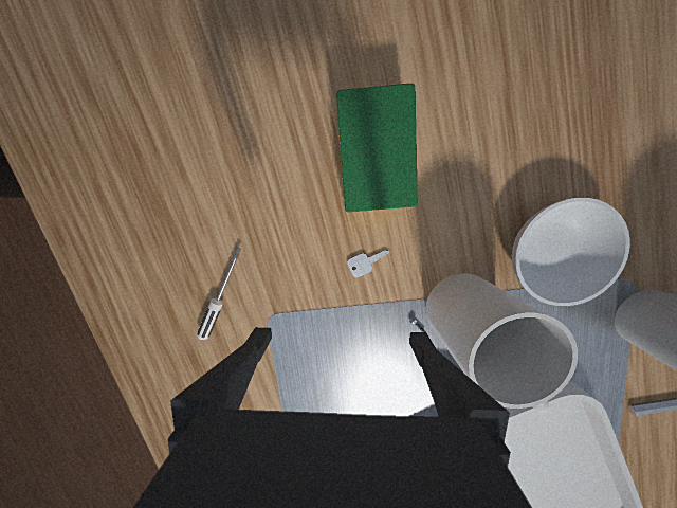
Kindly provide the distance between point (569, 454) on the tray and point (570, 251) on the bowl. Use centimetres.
That's roughly 22.5 cm.

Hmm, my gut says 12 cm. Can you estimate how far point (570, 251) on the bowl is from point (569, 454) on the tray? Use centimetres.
I'd say 22.5 cm.

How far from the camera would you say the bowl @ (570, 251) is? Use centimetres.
I'd say 23.4 cm.

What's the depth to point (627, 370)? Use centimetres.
Around 26.1 cm.

